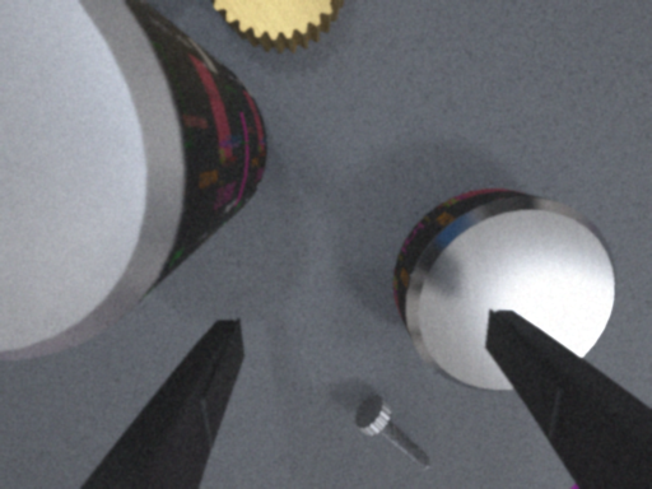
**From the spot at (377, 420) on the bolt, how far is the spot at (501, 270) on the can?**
I get 9.5 centimeters.

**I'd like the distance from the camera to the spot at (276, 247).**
17.2 centimeters or so.

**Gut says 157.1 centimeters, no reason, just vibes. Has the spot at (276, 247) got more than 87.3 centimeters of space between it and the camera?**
No.

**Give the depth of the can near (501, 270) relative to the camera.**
Approximately 14 centimeters.

